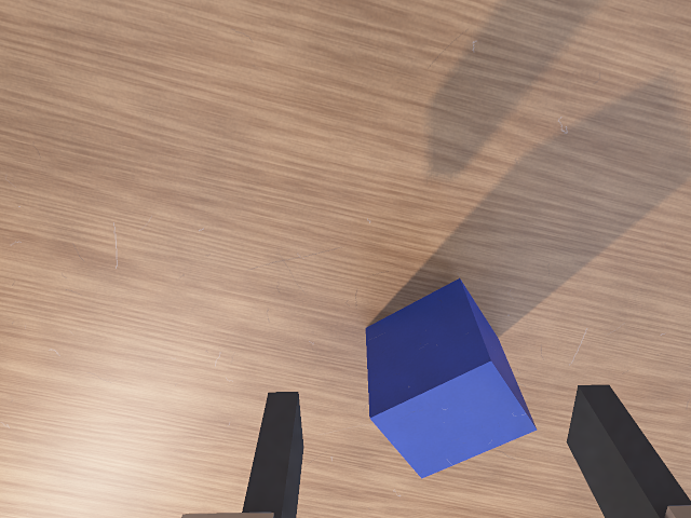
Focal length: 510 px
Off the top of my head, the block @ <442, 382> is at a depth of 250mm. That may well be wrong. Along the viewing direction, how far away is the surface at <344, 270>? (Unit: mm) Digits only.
172

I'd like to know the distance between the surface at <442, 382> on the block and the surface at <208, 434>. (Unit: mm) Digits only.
114

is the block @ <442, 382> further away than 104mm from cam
yes

